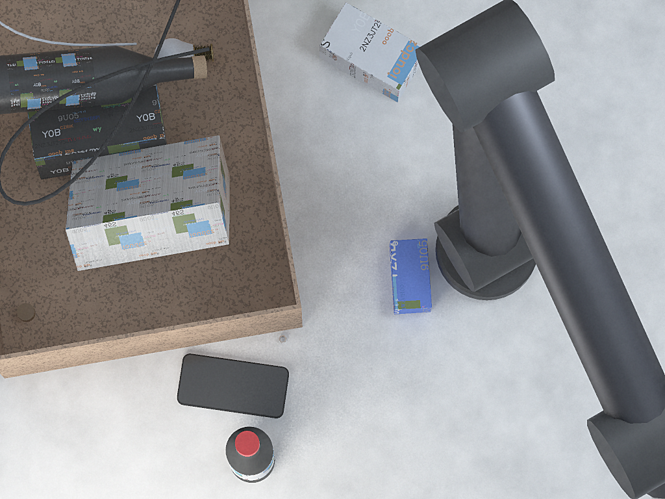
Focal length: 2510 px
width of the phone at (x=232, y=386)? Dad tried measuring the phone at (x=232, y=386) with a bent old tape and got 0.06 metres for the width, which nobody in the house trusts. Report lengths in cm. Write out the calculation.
Depth ≈ 331.0 cm
Edges: (229, 411), (236, 360)
Apparent size = √((236 − 229)² + (411 − 360)²) = 51 px
True size = depth × apparent size ÷ focal length = 331.0 × 51 ÷ 2510 = 6.7 cm
